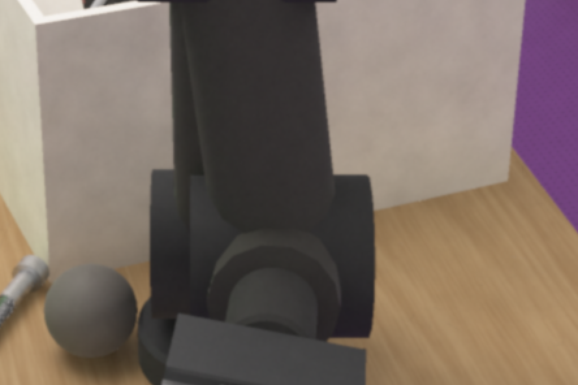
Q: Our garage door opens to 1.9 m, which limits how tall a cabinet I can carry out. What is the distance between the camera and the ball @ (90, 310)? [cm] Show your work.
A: Actual size ~ 6.5 cm
Edges: (44, 310), (137, 310)
Size in the image = 137 - 44 = 93 px
Focal length ~ 1760 px
Distance from the camera = focal length * actual size / size in the image = 1760 * 6.5 / 93 = 123.0 cm
